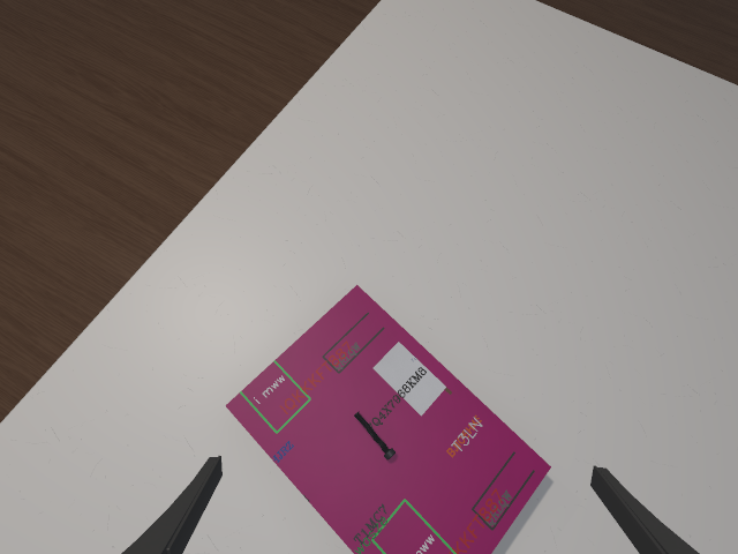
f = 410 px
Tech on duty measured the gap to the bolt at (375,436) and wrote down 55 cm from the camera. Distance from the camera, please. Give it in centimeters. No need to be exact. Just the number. 55
